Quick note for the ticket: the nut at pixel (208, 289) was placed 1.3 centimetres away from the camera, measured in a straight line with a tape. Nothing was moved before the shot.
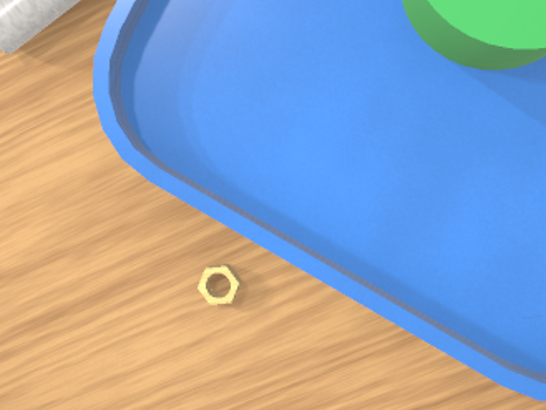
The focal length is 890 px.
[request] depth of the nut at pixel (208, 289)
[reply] Roughly 23.4 centimetres. The 1.3 centimetres figure must have the wrong number or unit.
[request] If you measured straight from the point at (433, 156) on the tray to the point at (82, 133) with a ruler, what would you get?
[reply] about 9.3 centimetres
